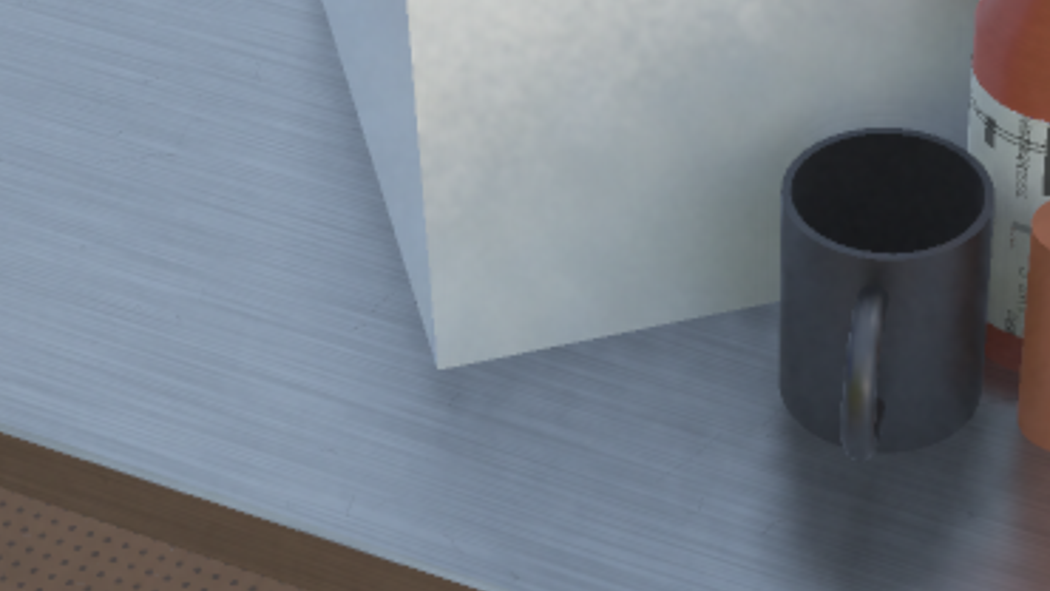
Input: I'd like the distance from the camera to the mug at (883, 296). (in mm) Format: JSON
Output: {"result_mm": 813}
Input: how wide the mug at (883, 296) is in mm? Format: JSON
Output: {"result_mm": 64}
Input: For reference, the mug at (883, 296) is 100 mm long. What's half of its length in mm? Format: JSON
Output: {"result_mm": 50}
